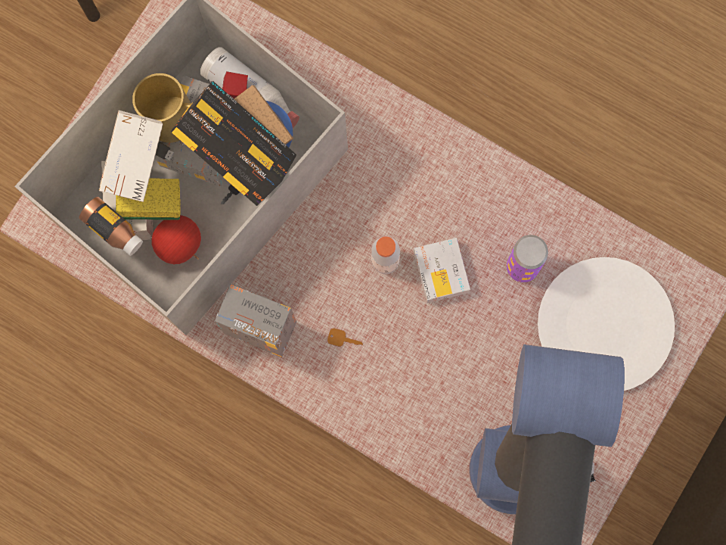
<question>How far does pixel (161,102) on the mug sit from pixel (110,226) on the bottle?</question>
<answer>~0.23m.</answer>
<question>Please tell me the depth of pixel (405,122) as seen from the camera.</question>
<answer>~2.43m.</answer>
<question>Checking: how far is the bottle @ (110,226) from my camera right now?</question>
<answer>~2.26m.</answer>
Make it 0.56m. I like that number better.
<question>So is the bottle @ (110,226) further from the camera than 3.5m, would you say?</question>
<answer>Nope.</answer>
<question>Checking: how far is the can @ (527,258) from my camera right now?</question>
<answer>~2.25m.</answer>
